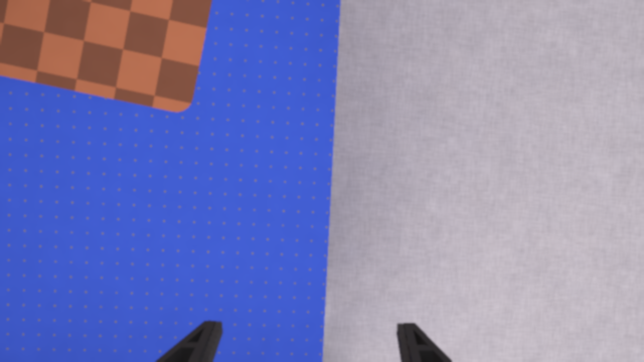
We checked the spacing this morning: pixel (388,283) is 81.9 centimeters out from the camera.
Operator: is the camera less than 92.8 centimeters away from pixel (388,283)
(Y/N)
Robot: Y
